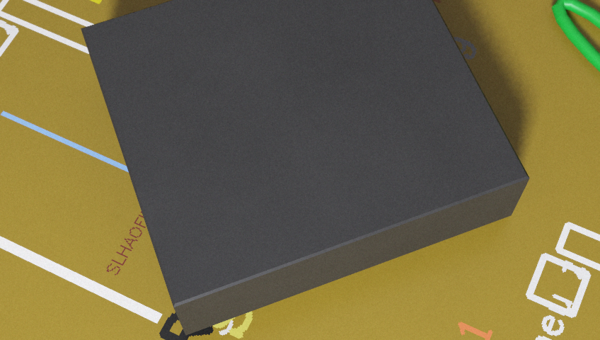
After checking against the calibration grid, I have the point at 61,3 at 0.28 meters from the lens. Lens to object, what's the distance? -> 0.28 meters
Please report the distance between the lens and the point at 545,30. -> 0.274 meters
